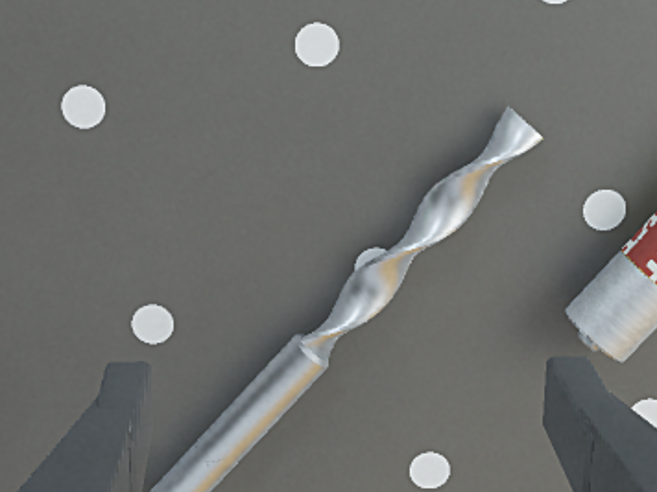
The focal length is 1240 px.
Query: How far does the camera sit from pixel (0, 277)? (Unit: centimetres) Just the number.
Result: 17.4
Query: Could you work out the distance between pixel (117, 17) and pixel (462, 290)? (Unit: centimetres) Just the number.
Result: 6.1
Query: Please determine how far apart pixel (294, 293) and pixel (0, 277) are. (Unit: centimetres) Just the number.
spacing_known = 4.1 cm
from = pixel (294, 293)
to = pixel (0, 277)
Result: 4.1
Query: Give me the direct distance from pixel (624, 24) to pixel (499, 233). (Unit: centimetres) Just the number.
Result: 3.3
